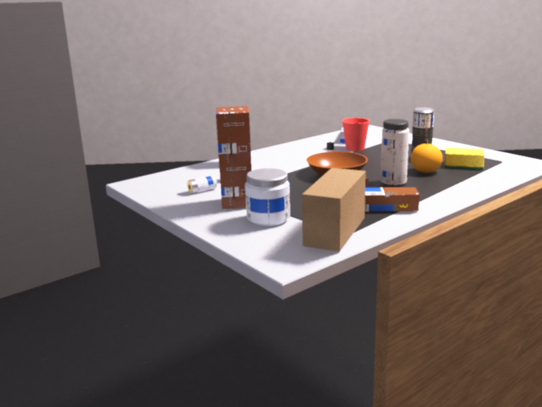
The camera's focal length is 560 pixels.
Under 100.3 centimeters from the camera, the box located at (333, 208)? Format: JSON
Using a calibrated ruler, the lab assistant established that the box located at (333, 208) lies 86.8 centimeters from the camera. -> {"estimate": true}
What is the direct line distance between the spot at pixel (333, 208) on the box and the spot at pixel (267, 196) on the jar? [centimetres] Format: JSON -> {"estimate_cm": 14.7}
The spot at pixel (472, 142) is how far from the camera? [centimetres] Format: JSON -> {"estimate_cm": 456.4}
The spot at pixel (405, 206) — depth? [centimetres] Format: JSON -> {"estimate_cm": 103.7}
